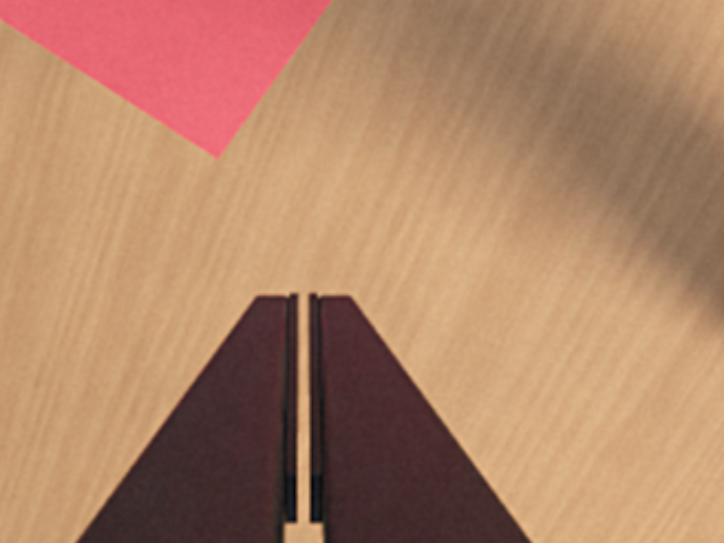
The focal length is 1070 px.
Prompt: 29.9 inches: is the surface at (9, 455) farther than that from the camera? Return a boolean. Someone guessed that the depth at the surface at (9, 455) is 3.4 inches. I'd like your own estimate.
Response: false

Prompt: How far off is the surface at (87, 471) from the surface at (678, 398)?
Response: About 11.1 inches.

